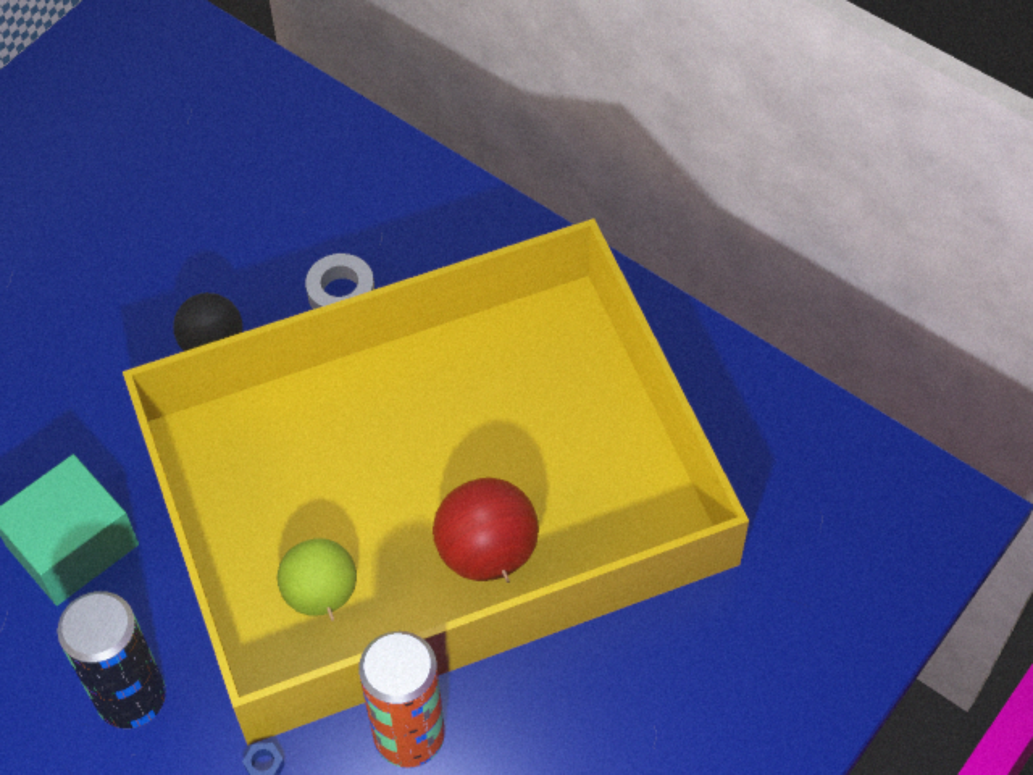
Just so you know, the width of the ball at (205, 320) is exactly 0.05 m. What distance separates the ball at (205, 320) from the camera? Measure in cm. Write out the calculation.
Real span = 5.0 cm, as given
Opposite edges: (174, 328), (235, 308)
Apparent span = √((235 - 174)² + (328 - 308)²) = 64 px
Focal length ≈ 1870 px
Distance = focal length × real span / apparent span = 1870 × 5.0 / 64 = 146.1 cm
